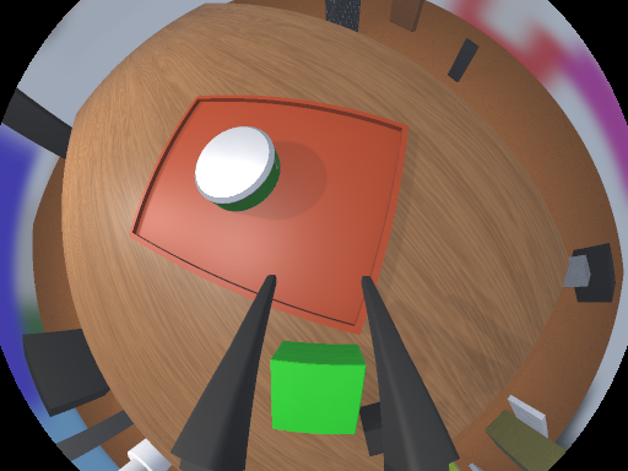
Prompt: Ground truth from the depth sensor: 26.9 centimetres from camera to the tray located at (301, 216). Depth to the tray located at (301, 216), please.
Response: 26.9 centimetres

